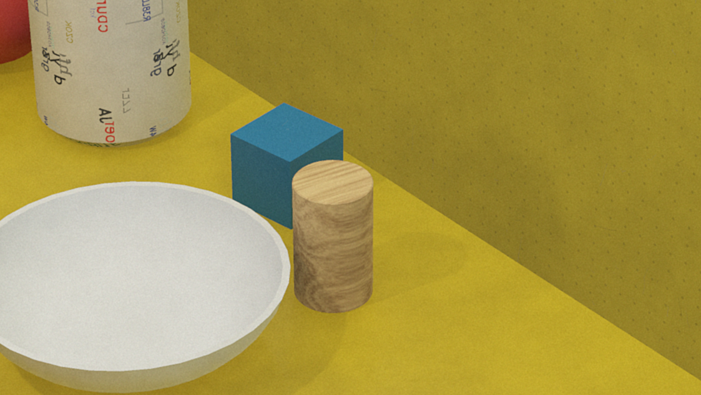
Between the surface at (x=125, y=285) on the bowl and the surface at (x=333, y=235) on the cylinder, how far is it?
About 9.3 cm.
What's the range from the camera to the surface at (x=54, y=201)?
I'd estimate 96.9 cm.
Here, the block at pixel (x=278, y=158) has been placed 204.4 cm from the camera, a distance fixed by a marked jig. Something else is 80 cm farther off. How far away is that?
That would be 284.4 cm.
